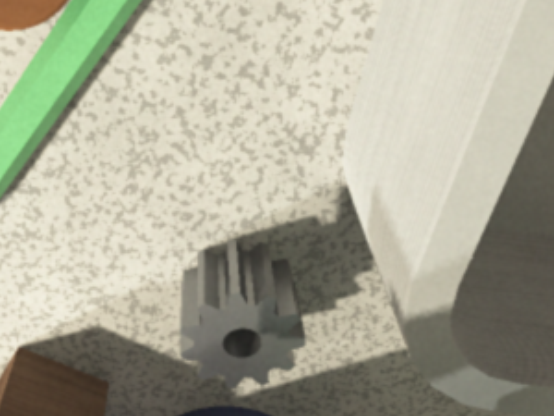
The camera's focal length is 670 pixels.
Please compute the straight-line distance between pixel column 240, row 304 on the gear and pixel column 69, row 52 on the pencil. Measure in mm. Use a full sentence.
From pixel column 240, row 304 on the gear to pixel column 69, row 52 on the pencil it is 66mm.
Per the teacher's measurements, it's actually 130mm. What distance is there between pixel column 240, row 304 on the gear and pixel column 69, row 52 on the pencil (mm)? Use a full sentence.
A straight line from pixel column 240, row 304 on the gear to pixel column 69, row 52 on the pencil would be 130mm long.
